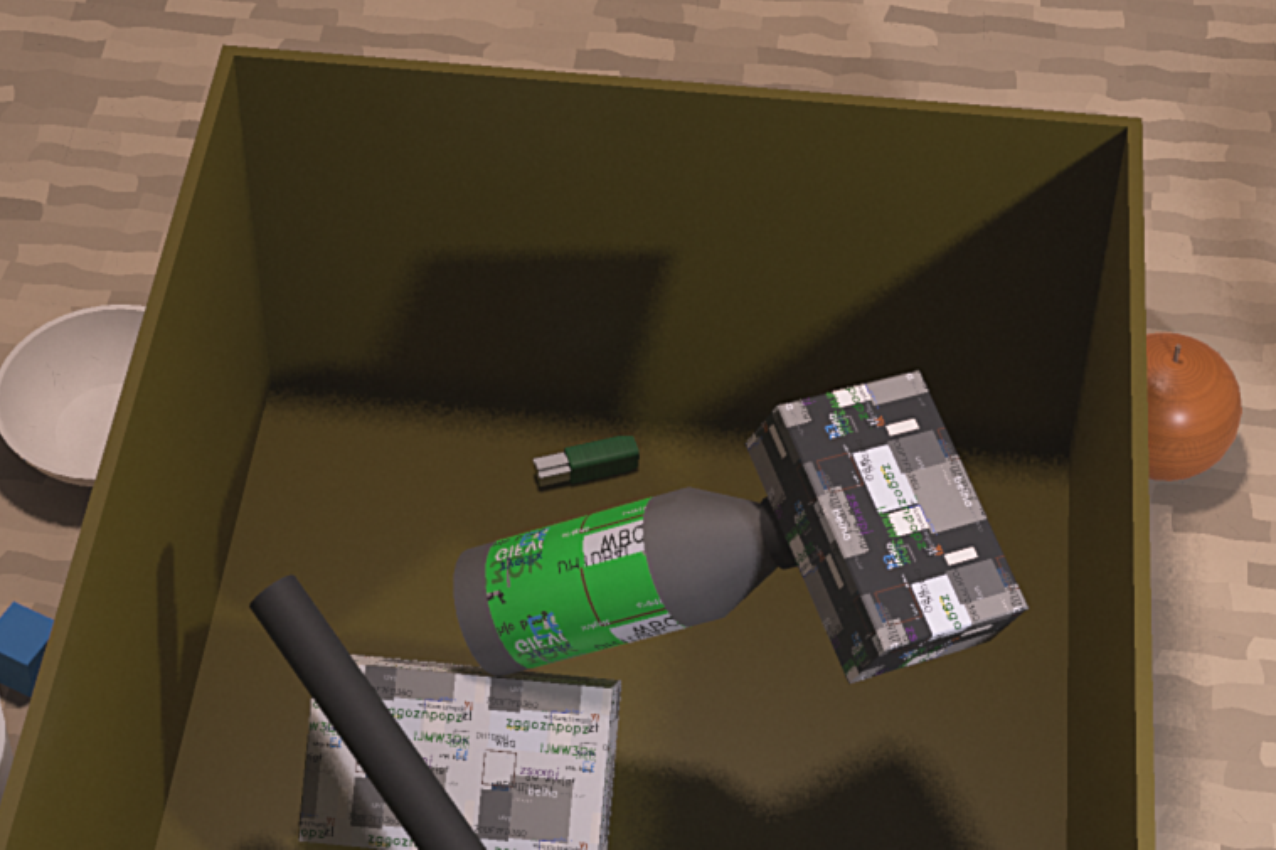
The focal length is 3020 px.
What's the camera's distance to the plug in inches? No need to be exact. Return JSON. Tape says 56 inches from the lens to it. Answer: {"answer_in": 56}
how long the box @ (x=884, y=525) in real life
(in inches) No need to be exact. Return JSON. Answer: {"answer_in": 4}
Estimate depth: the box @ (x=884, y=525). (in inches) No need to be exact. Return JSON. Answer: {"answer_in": 45}
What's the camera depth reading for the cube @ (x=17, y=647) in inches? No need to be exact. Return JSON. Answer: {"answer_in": 53}
